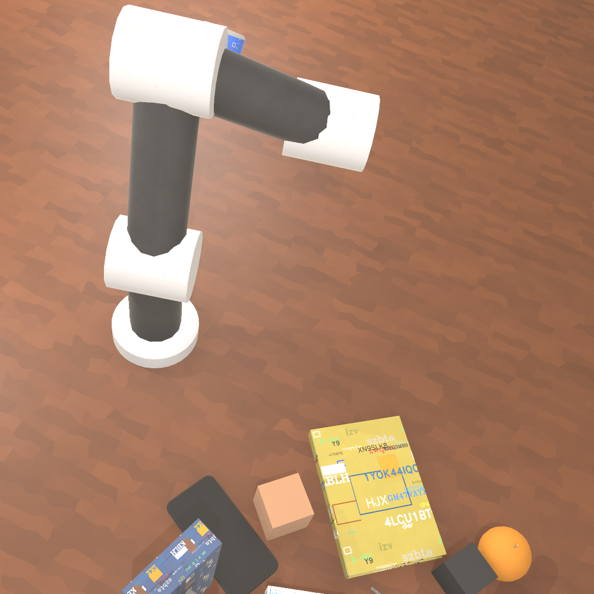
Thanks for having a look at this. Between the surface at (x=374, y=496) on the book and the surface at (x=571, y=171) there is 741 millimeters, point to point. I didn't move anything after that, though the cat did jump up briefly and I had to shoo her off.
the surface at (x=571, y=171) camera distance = 1214 millimeters
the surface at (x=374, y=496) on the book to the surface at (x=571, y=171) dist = 741 millimeters
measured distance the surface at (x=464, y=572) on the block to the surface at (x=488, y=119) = 842 millimeters
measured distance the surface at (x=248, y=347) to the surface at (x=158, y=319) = 142 millimeters
